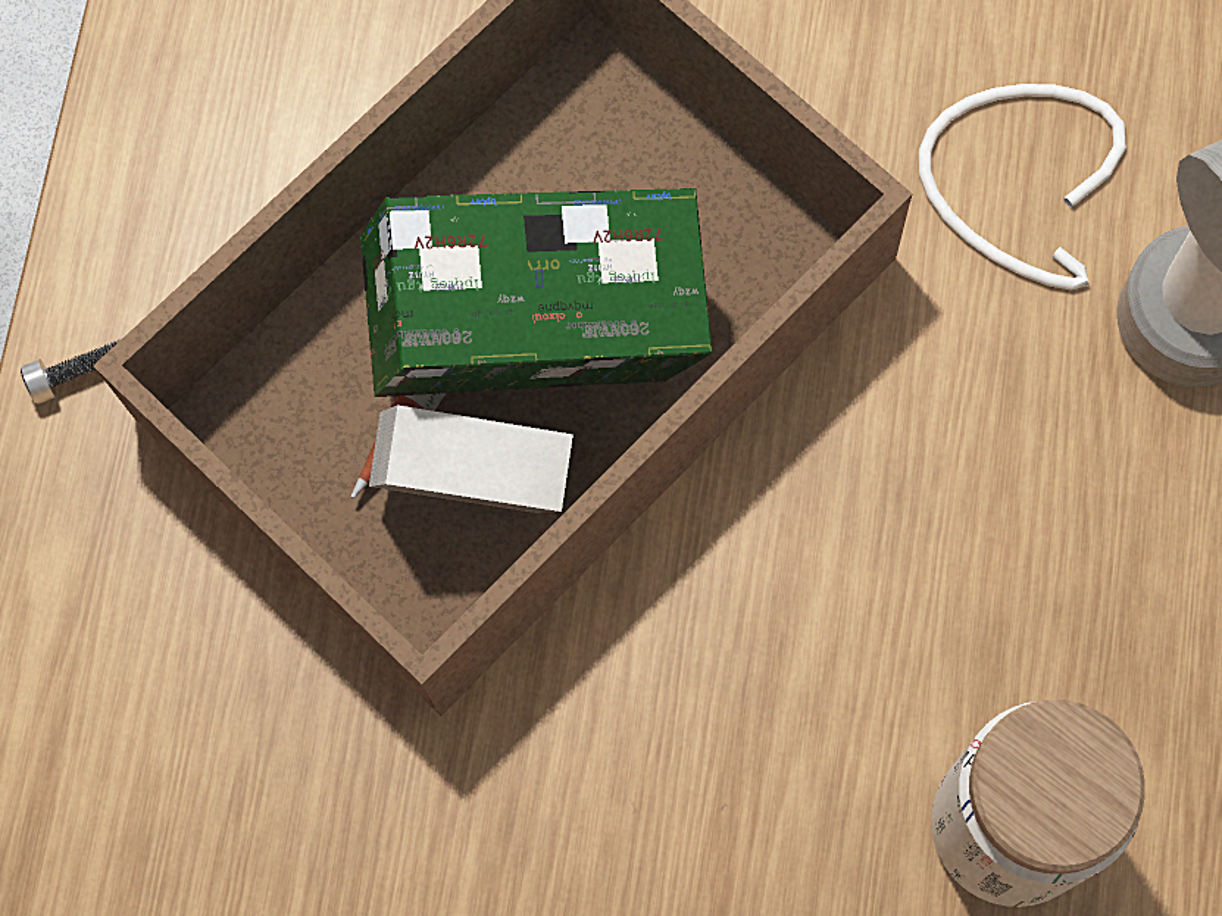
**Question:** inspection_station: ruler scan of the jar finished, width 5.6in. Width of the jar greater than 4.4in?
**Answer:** yes

